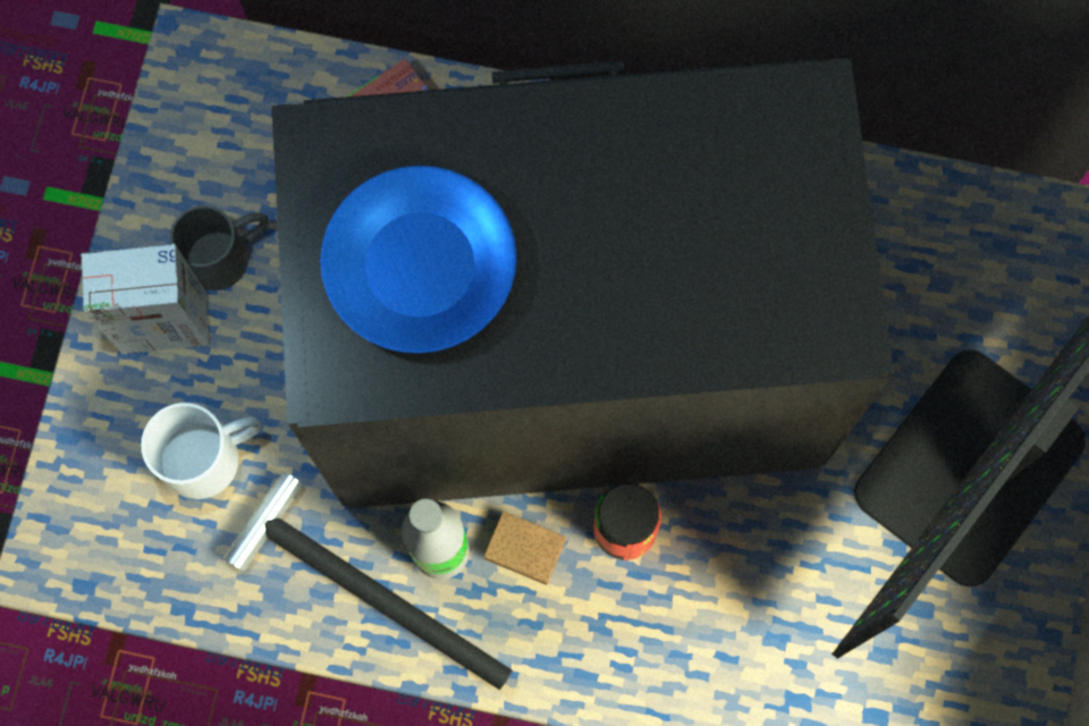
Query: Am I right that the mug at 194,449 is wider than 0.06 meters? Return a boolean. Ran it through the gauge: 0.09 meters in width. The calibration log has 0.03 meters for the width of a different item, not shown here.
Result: True
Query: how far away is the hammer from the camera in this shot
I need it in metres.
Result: 1.69 meters from the camera.
